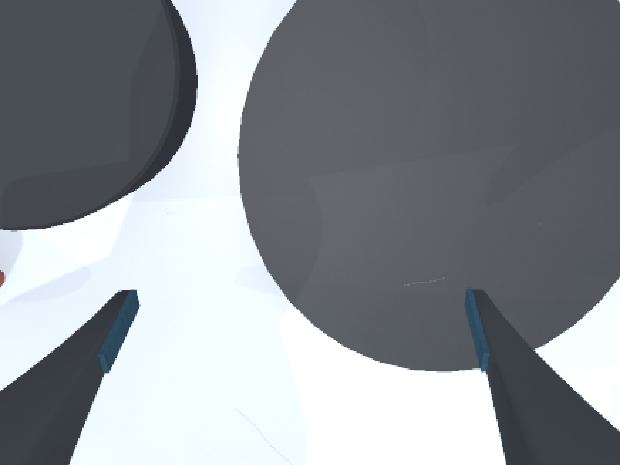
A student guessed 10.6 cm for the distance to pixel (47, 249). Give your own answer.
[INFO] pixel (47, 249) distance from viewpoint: 13.2 cm
